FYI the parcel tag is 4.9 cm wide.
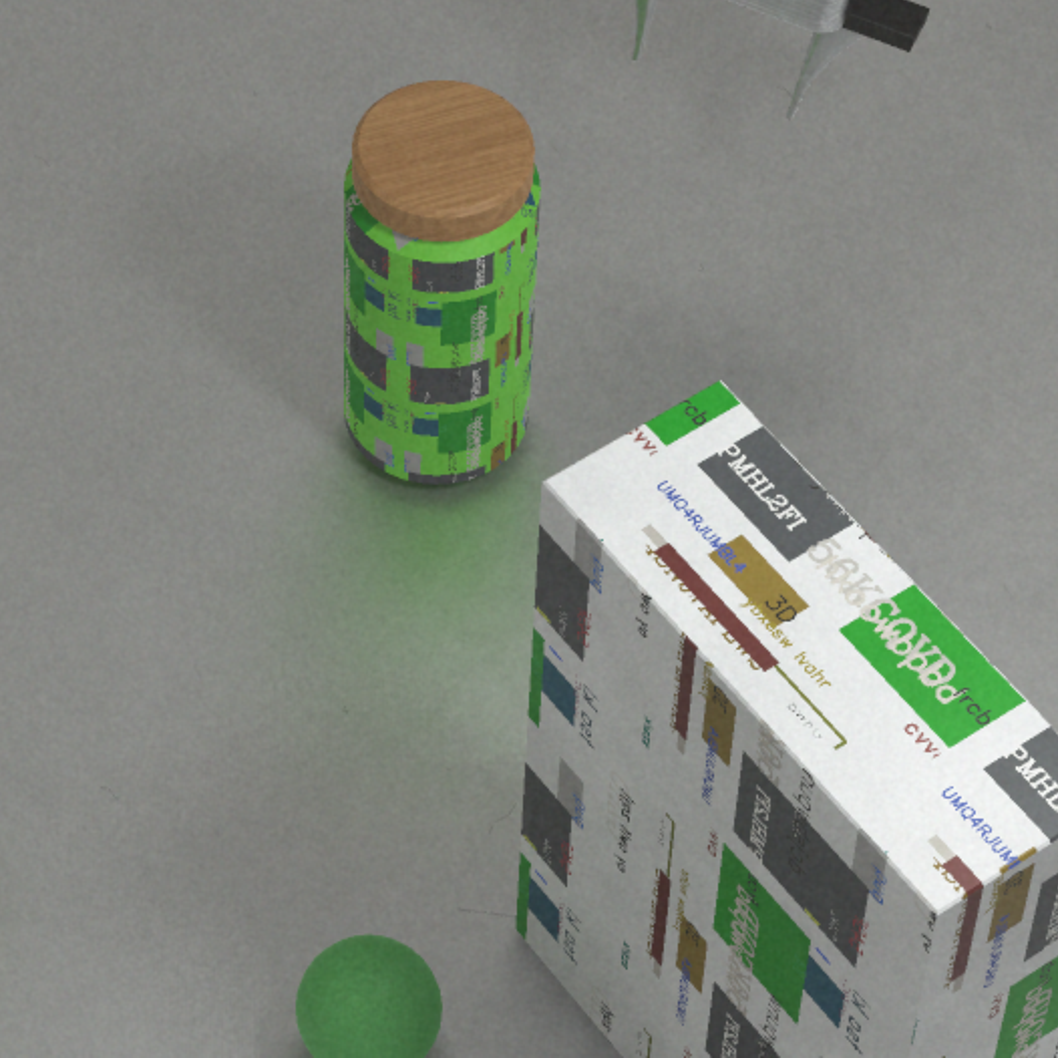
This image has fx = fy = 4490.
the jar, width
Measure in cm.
5.8

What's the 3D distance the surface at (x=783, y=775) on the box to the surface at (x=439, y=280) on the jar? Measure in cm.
28

